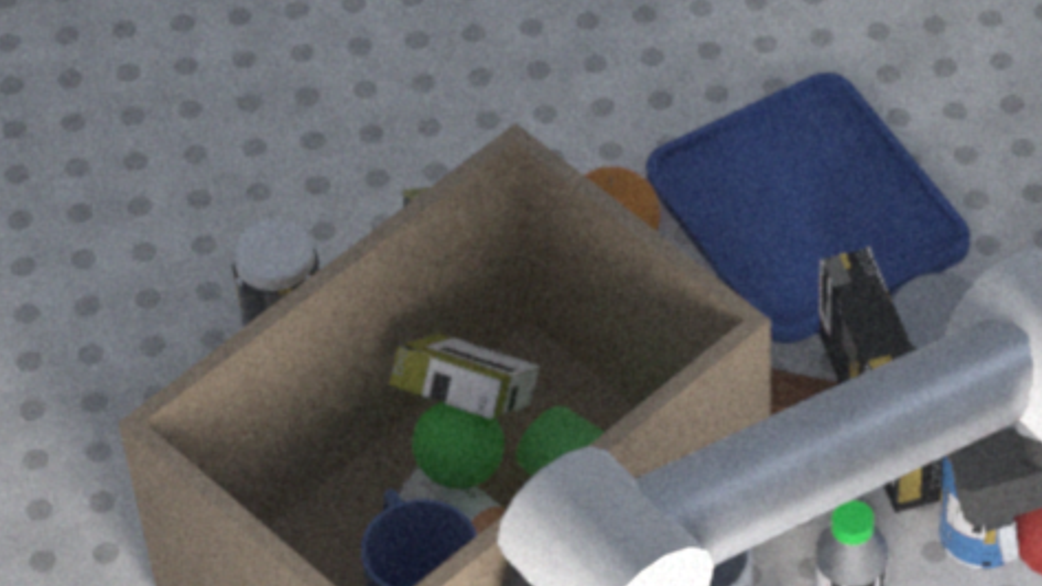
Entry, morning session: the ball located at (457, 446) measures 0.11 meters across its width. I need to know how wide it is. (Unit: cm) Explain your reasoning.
True span = 11.0 cm (from the question)
No estimate is needed, so the answer is 11.0 cm.
